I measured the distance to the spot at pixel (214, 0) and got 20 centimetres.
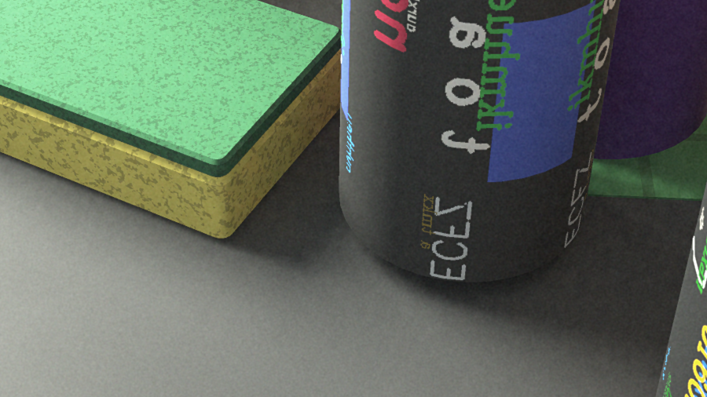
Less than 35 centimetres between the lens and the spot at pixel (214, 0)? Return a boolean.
True

